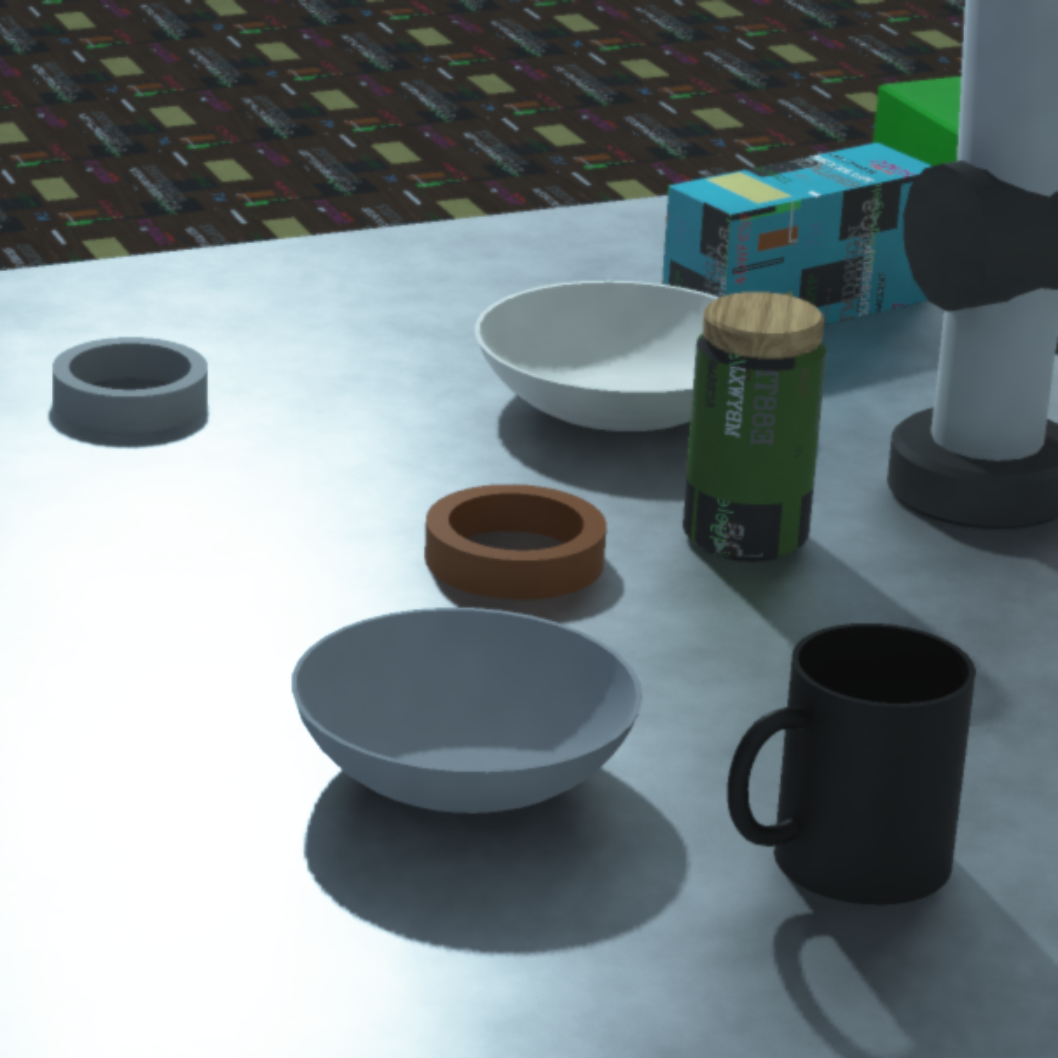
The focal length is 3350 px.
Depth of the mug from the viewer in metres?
1.53 m.
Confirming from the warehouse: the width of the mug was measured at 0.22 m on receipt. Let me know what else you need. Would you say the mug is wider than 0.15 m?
Yes.
